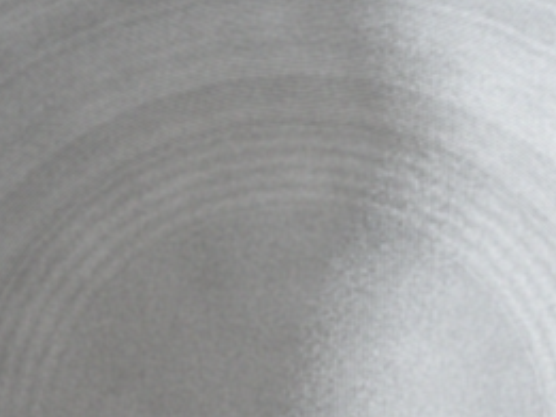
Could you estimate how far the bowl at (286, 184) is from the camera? 13.9 cm
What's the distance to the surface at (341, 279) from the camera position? 14.3 cm
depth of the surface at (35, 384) 14.6 cm
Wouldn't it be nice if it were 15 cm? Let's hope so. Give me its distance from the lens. 14.6 cm
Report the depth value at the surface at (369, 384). 14.6 cm
